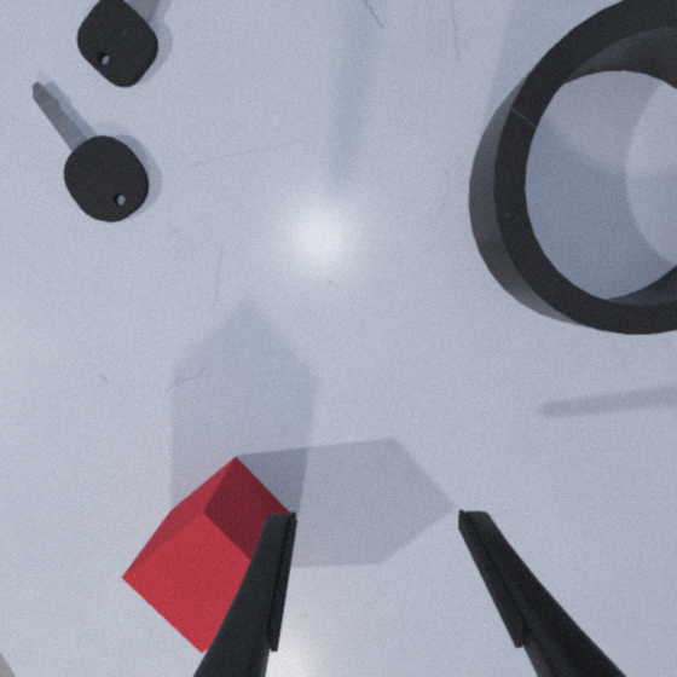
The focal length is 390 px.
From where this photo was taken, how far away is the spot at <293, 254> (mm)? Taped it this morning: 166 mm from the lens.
166 mm.
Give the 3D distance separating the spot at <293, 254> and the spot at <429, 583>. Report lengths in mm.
Roughly 168 mm.
